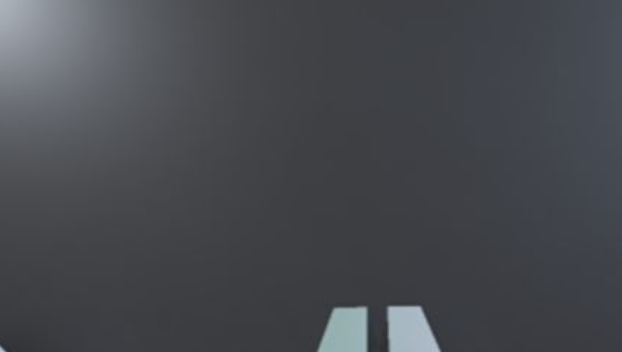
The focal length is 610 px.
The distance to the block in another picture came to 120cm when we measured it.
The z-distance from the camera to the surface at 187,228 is 19.6cm.
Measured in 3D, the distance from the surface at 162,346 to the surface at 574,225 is 12.9cm.
